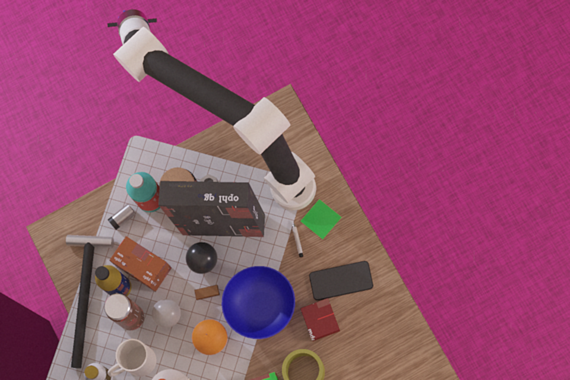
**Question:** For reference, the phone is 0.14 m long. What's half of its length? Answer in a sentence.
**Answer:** That comes to 0.07 m.

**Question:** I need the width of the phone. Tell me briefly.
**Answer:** 0.07 m wide.

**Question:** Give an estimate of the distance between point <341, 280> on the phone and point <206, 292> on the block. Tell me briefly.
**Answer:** 0.31 m

